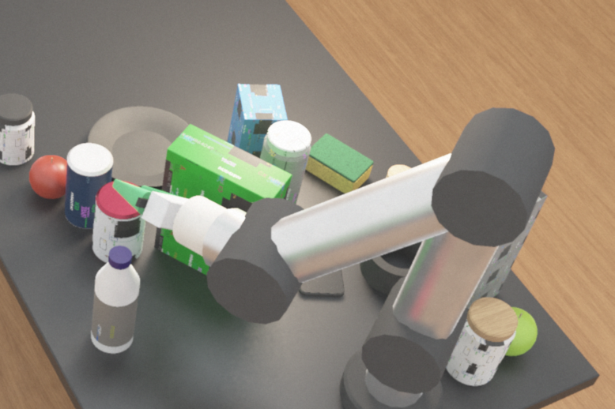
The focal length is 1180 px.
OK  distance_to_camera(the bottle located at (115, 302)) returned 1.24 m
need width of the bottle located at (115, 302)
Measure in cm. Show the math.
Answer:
Depth = 124.0 cm (as stated)
Edges: (94, 297), (137, 301)
Span in pixels = sqrt((137 - 94)^2 + (301 - 297)^2) = 43 px
Physical span = depth * span in pixels / focal length = 124.0 * 43 / 1180 = 4.5 cm
